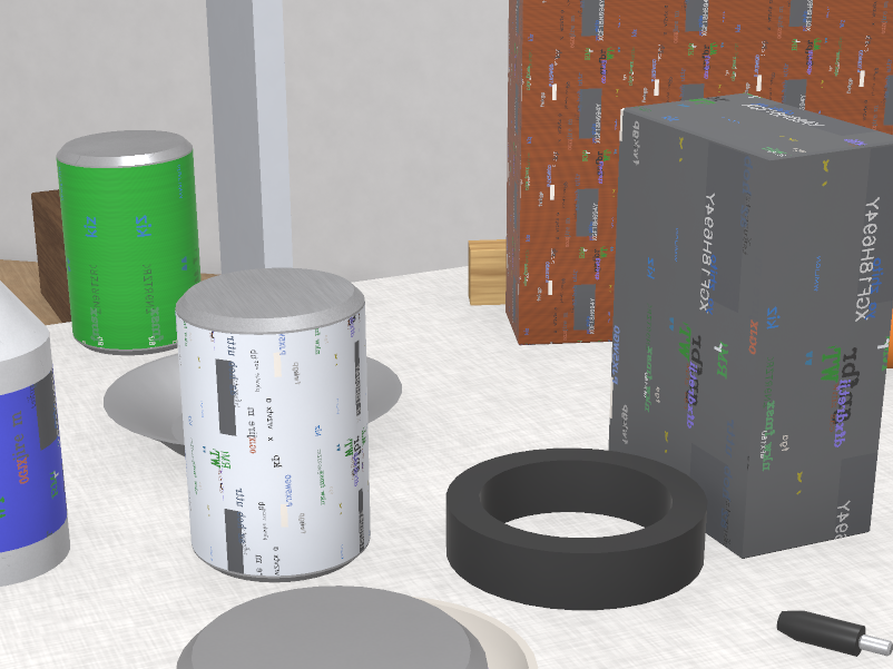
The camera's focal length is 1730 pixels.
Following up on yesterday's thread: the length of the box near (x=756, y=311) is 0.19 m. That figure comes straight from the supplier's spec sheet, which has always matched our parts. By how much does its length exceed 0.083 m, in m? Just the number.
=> 0.107
